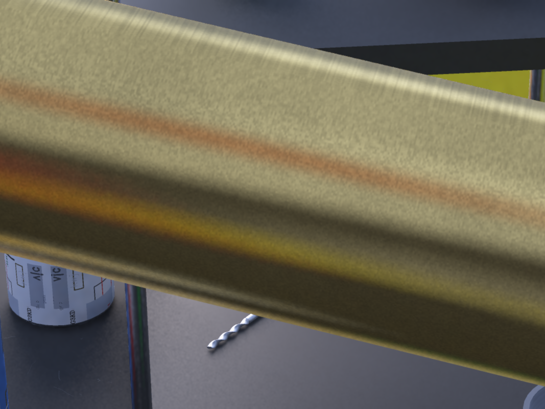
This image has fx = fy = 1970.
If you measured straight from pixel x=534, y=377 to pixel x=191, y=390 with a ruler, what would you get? about 66.6 centimeters
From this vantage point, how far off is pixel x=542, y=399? about 99.8 centimeters
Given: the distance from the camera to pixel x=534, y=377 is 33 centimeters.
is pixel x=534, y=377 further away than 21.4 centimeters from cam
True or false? true
